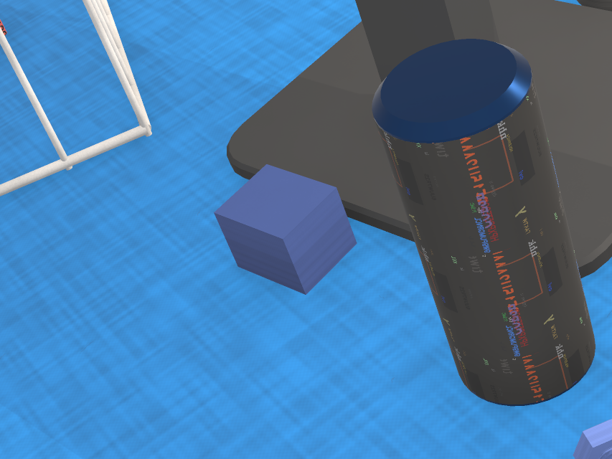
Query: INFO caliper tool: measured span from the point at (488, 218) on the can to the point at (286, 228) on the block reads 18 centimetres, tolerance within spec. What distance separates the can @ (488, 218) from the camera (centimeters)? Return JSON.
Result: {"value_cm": 54}
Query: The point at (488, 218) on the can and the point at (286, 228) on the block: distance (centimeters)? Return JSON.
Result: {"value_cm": 18}
